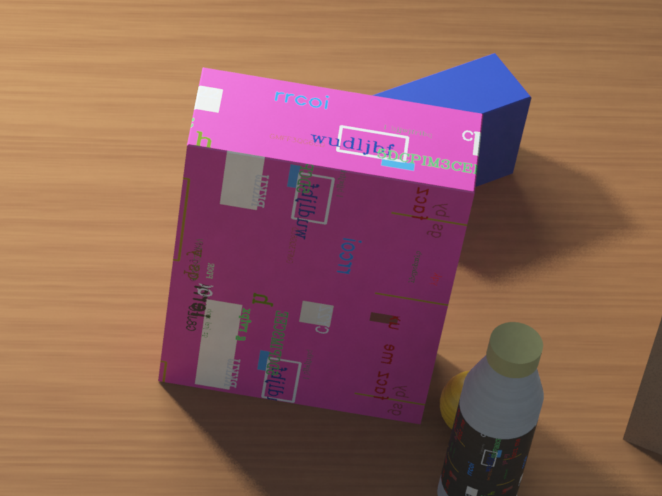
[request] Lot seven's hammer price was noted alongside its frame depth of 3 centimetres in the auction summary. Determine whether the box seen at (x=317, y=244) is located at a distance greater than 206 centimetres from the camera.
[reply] no
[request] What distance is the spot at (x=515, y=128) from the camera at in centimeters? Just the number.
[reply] 188
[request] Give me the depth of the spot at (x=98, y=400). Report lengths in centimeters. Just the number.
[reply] 176
